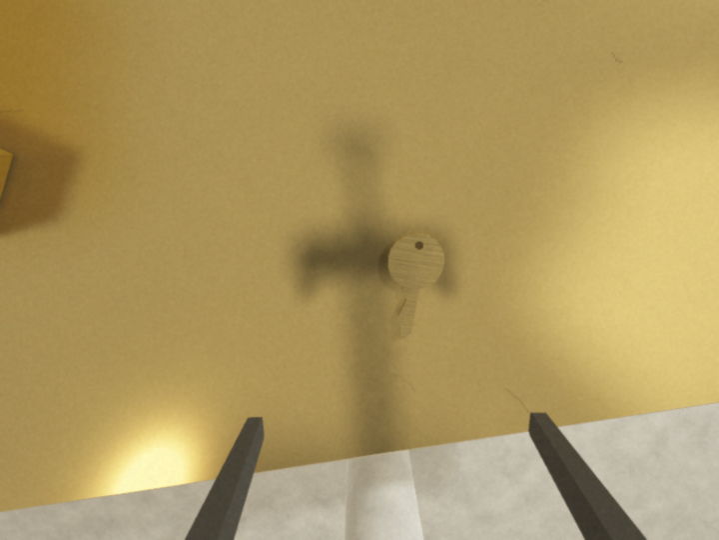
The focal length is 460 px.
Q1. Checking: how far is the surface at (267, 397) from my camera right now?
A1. 23.1 centimeters

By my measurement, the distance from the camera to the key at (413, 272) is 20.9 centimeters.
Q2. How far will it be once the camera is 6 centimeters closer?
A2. 14.9 centimeters

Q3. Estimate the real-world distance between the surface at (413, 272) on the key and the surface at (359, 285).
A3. 2.6 centimeters

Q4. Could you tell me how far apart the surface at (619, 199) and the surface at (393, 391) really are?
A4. 13.7 centimeters

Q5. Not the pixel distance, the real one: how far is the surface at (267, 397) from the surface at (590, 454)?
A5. 106.6 centimeters

